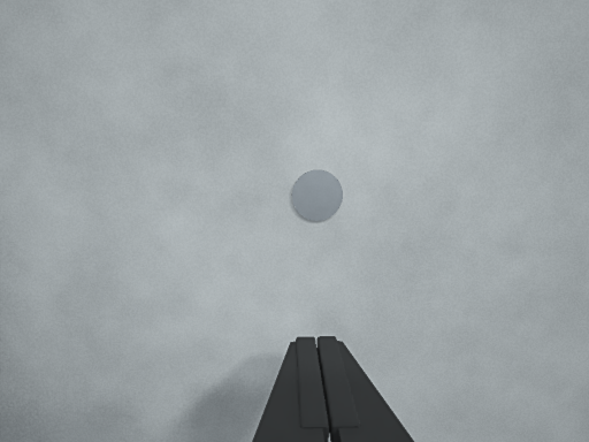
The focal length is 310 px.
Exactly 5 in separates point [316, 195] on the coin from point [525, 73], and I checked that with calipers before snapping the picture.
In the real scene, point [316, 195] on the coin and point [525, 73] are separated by 5 in, point to point.
